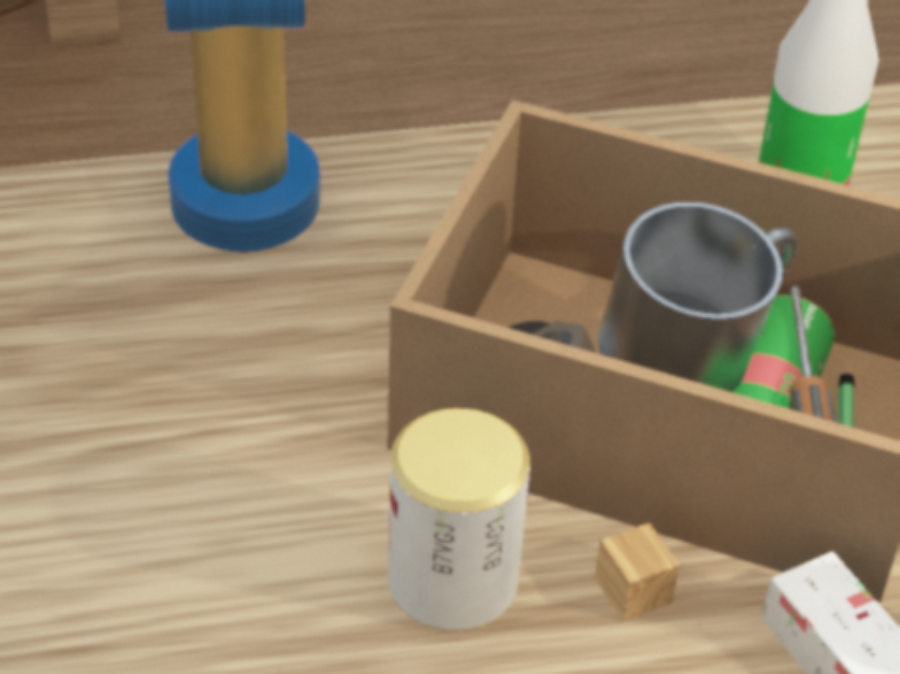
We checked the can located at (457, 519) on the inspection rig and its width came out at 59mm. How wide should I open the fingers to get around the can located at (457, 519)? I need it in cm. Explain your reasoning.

Physical span = 5.9 cm (your figure)
So the width is 5.9 cm.
